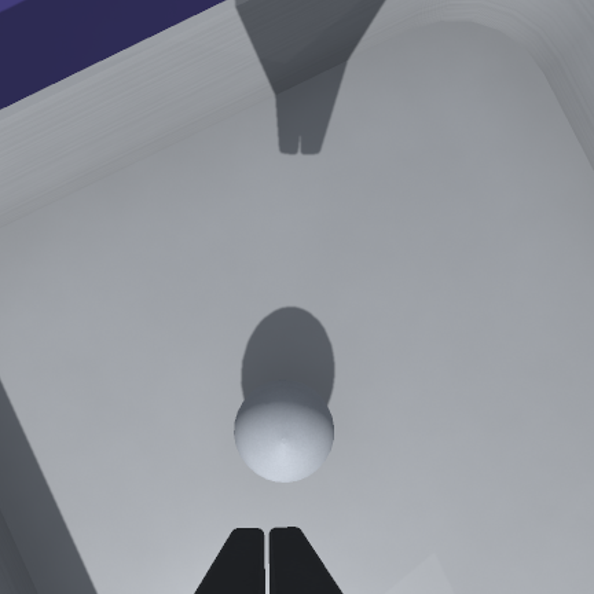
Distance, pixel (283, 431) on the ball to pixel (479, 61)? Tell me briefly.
Roughly 18.3 cm.
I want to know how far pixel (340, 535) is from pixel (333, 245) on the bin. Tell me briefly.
Estimated: 12.7 cm.
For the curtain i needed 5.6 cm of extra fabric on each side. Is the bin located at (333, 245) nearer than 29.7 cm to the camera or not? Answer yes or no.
Yes.
